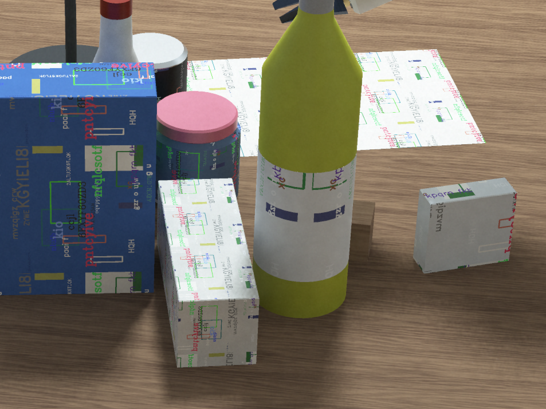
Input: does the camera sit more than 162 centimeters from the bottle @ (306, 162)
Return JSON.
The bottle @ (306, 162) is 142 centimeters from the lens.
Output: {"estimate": false}
